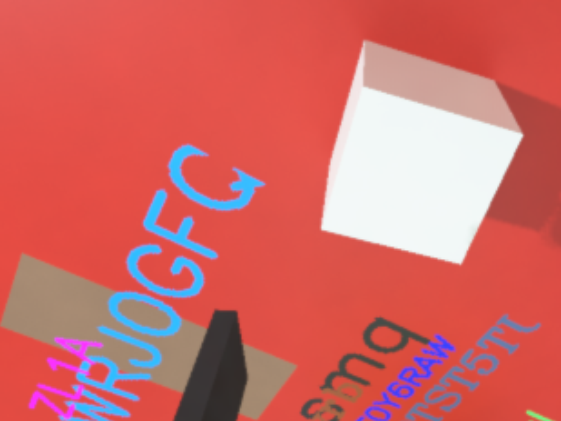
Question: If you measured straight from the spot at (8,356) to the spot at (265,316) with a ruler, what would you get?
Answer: 107 mm.

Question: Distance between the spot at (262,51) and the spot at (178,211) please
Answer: 61 mm.

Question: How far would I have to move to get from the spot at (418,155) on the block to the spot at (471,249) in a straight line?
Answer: 70 mm.

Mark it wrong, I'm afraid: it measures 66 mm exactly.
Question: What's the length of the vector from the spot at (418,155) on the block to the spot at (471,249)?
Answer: 66 mm.

